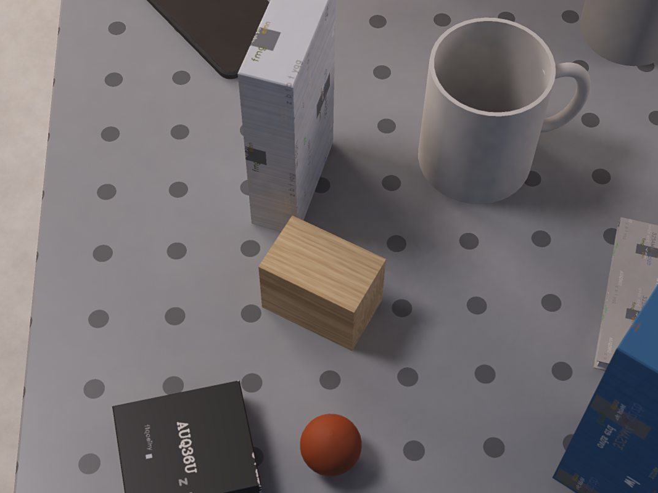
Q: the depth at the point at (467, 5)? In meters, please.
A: roughly 0.978 meters
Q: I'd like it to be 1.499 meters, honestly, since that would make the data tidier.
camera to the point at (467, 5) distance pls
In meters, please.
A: roughly 0.978 meters
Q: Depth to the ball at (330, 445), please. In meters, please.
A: roughly 0.739 meters
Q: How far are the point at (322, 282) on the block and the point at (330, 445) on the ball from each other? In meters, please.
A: roughly 0.108 meters
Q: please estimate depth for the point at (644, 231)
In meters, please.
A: roughly 0.853 meters
